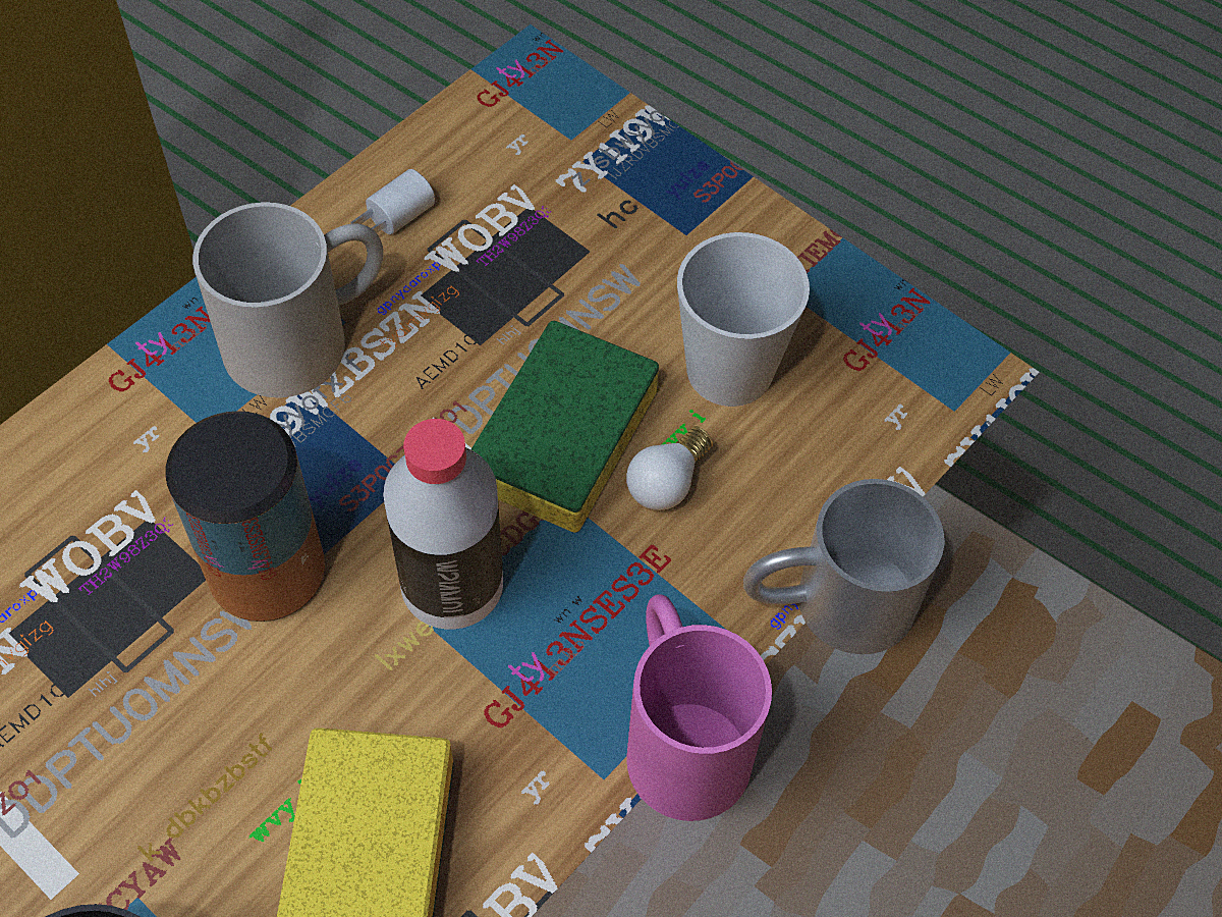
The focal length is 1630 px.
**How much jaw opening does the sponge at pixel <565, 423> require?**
~0.078 meters

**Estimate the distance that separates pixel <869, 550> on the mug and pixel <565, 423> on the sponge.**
~0.19 meters

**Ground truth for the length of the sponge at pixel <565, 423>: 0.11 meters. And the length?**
0.11 meters

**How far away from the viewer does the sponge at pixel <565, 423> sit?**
~0.892 meters

